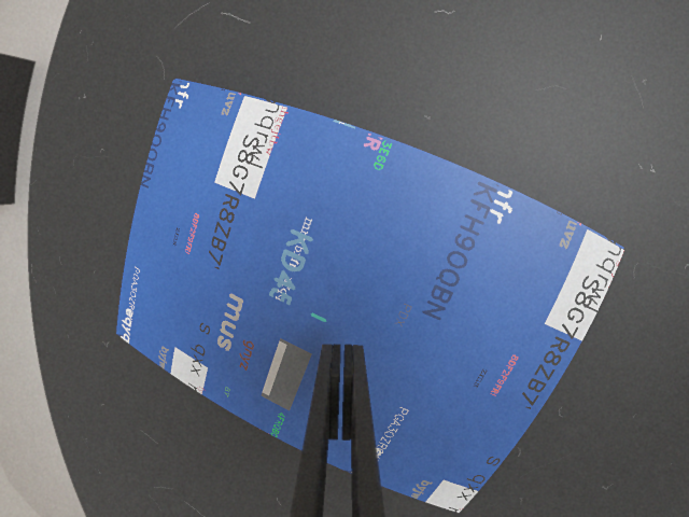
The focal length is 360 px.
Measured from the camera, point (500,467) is 5.8 inches away.
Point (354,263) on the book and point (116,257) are 6 inches apart.
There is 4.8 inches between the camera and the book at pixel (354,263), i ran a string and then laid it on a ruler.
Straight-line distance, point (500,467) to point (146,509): 10.8 inches.
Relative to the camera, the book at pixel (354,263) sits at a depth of 4.8 inches.
